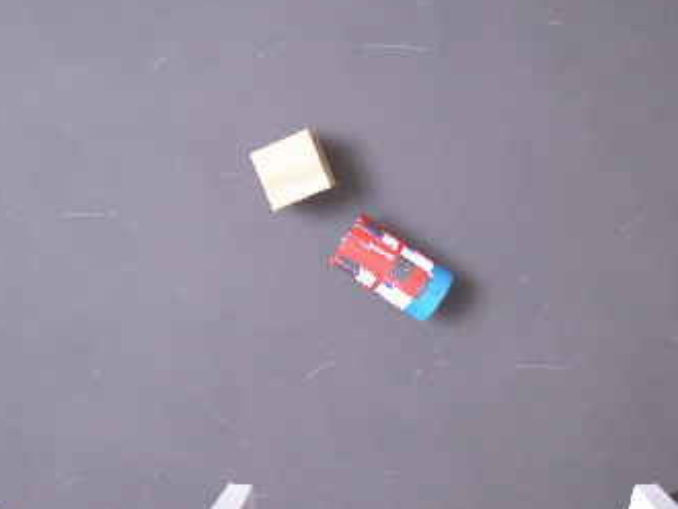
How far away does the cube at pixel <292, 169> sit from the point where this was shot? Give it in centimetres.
The camera is 31.1 cm from the cube at pixel <292, 169>.

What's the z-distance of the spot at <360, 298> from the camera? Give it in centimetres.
Its depth is about 35.2 cm.

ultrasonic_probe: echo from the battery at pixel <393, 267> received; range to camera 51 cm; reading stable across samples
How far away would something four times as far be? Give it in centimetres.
Going by the figure you gave, it's 204 cm.

